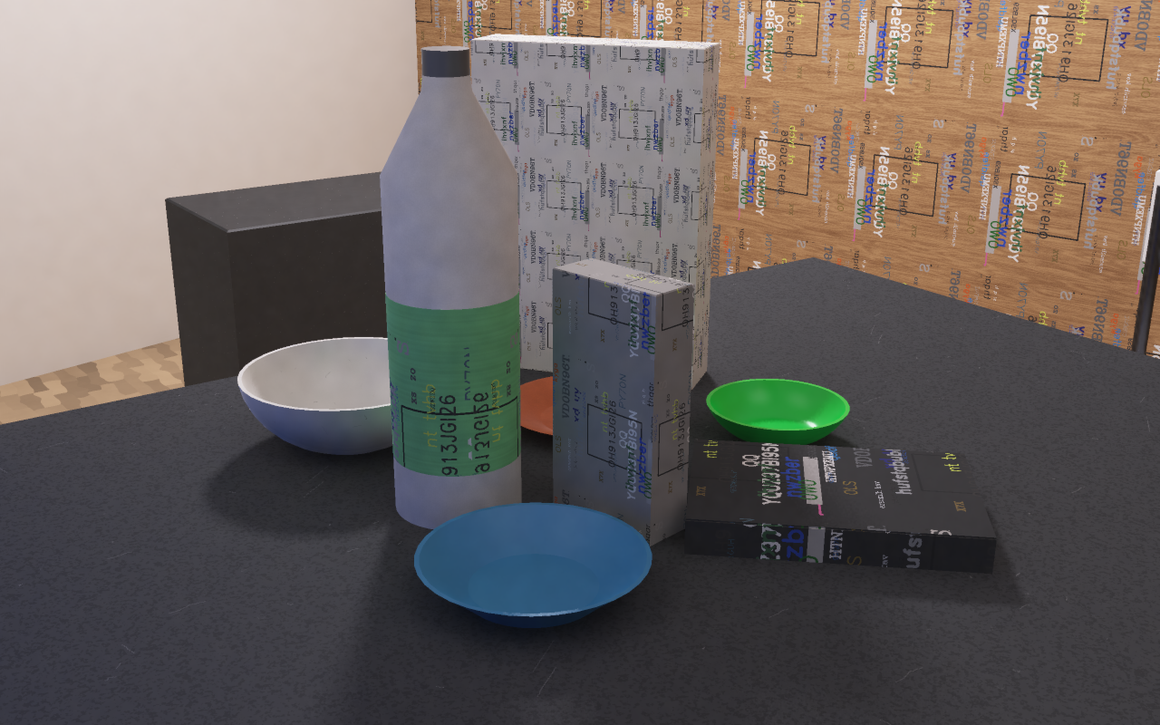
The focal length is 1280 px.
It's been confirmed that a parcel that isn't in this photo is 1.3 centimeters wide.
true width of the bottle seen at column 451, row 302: 8.6 centimeters.
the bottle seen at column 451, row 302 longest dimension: 30.2 centimeters.
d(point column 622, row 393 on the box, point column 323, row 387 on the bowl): 33.4 centimeters.
